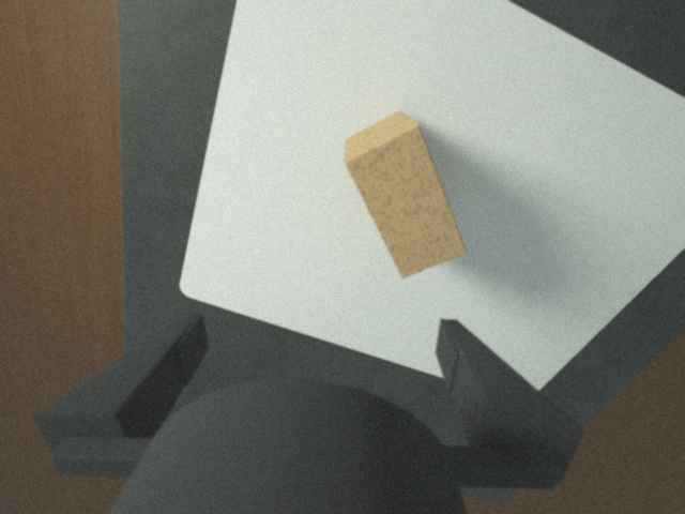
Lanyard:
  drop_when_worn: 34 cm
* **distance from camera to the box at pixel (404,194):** 19 cm
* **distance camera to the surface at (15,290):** 138 cm
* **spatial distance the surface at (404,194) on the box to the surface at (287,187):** 11 cm
